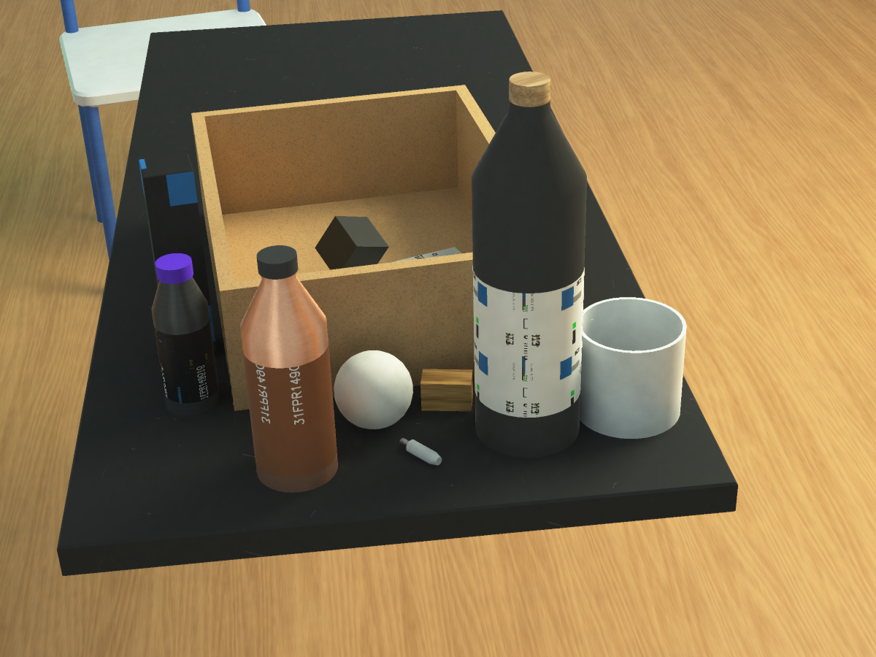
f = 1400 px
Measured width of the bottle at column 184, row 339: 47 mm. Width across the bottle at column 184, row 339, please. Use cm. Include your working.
Real size ≈ 4.7 cm (from the question)
So the width is 4.7 cm.
